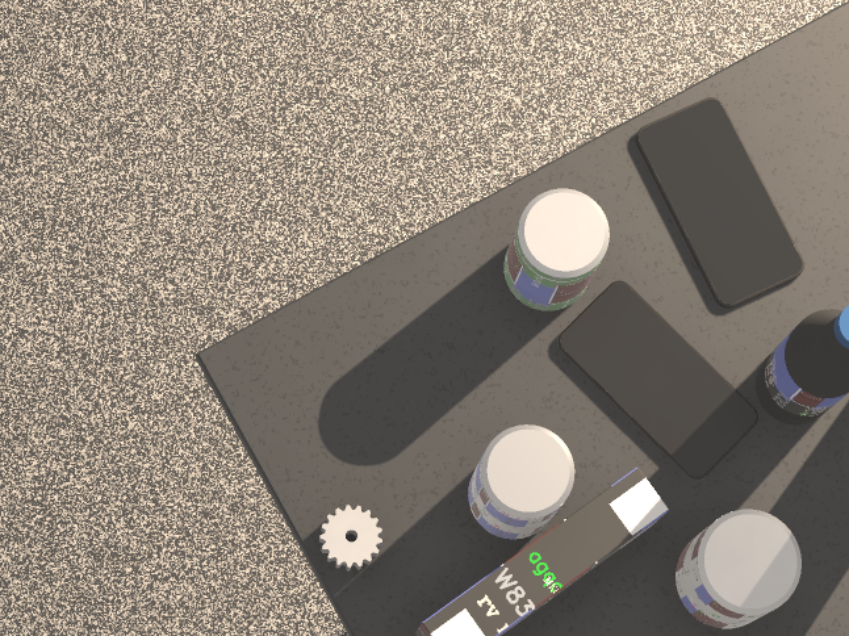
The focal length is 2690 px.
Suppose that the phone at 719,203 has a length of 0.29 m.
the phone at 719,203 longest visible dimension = 0.29 m
